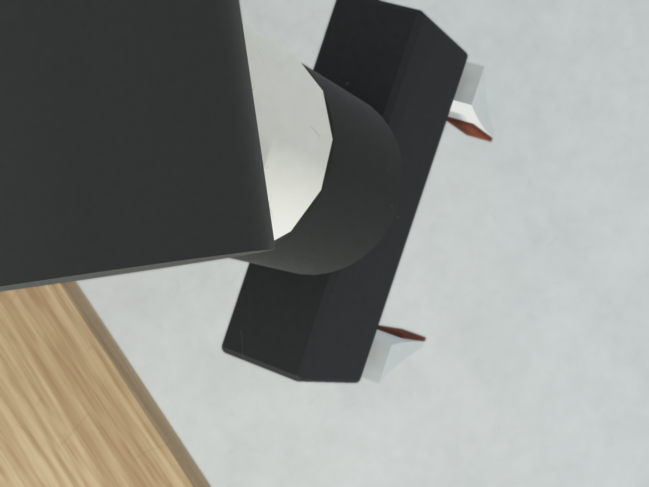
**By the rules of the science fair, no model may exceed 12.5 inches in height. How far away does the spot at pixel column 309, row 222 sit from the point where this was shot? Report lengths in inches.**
about 11.6 inches

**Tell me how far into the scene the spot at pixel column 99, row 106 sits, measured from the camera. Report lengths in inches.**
about 7.9 inches

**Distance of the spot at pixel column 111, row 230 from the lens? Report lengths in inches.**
about 7.9 inches

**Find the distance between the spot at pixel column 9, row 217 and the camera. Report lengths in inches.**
about 7.8 inches

